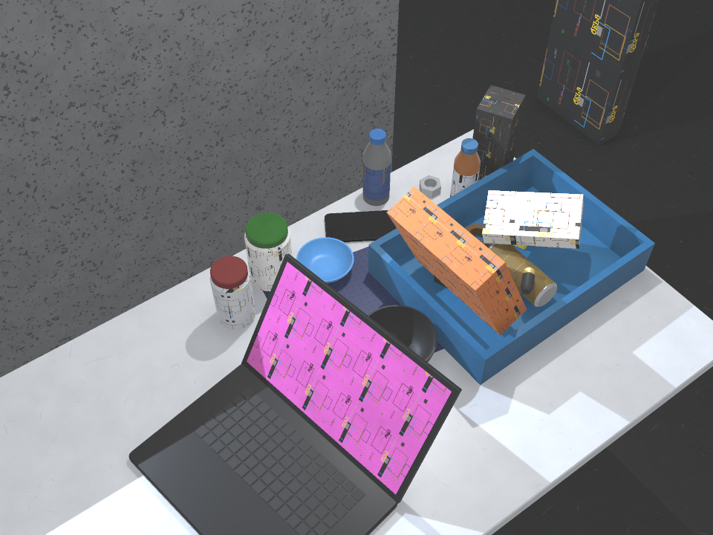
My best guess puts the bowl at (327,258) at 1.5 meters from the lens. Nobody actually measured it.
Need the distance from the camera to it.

Around 1.59 meters

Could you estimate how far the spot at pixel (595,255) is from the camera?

Around 1.59 meters

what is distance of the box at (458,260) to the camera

Around 1.33 meters

